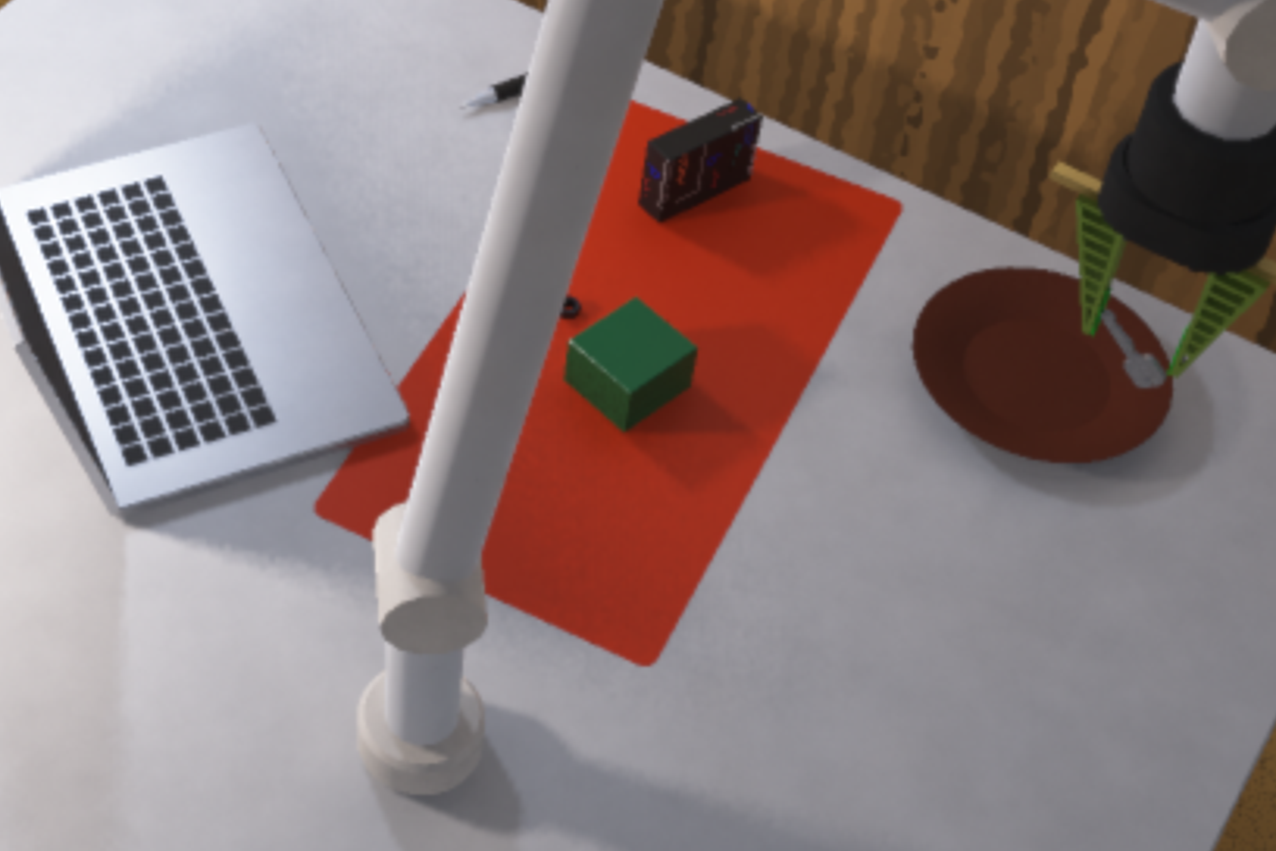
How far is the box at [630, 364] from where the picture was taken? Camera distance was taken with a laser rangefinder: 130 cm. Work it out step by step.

Depth = 130.0 cm, as given
Answer: 130.0 cm
